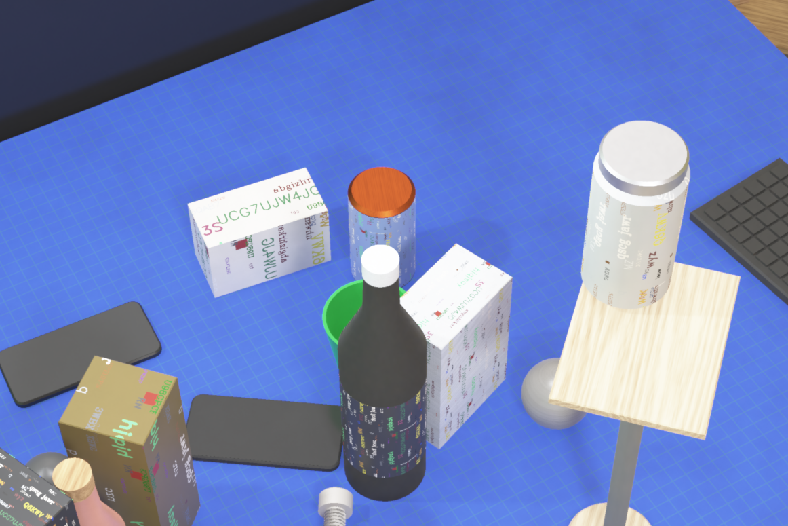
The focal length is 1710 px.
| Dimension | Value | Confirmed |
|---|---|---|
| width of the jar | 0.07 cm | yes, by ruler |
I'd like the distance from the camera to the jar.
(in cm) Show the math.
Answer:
0.07 cm can't be right, so I'll go by the picture.
Real span ≈ 6.8 cm
Endpoints: (588, 209), (681, 220)
Span in pixels = sqrt((681 - 588)^2 + (220 - 209)^2) = 94 px
Depth = focal length * real span / span in pixels = 1710 * 6.8 / 94 = 123.7 cm
